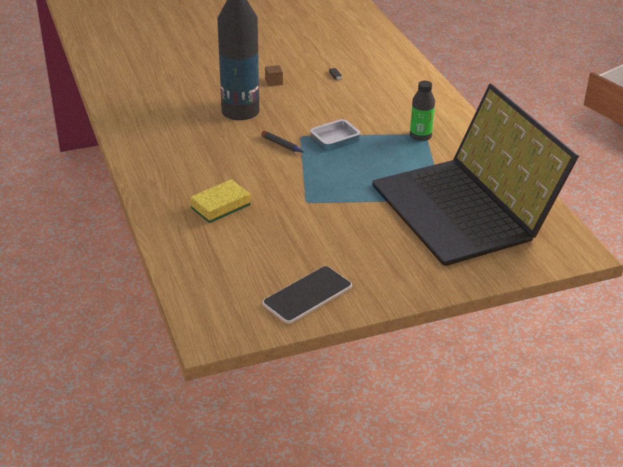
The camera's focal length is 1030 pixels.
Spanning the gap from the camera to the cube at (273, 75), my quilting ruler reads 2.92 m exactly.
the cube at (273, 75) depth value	2.92 m.
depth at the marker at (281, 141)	2.67 m.
